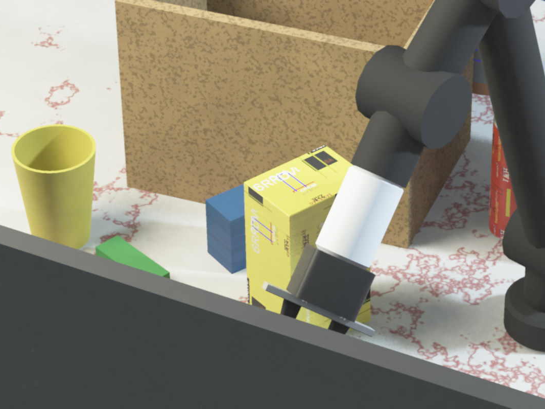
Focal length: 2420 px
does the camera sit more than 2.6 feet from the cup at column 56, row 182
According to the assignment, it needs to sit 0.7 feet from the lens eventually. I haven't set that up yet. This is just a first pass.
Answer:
Yes.
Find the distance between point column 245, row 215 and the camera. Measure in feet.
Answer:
I'd estimate 7.2 feet.
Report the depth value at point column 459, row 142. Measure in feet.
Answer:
Roughly 8.1 feet from the viewpoint.
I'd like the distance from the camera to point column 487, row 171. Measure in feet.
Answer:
Roughly 8.1 feet from the viewpoint.
